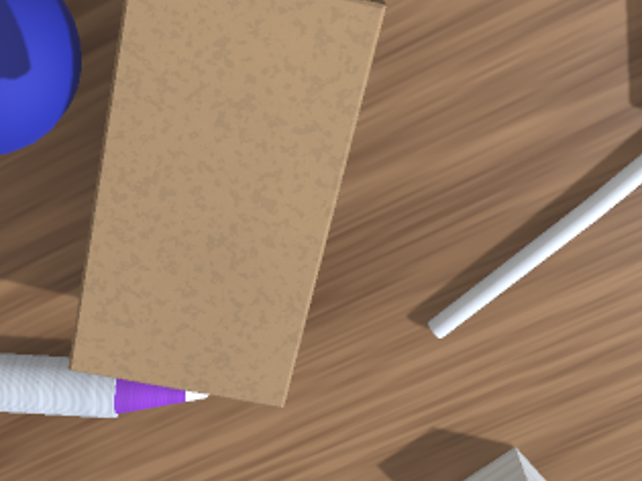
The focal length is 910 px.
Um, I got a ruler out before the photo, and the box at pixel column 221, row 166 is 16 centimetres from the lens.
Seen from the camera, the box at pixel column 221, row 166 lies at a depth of 16 centimetres.
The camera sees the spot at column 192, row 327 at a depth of 17 centimetres.
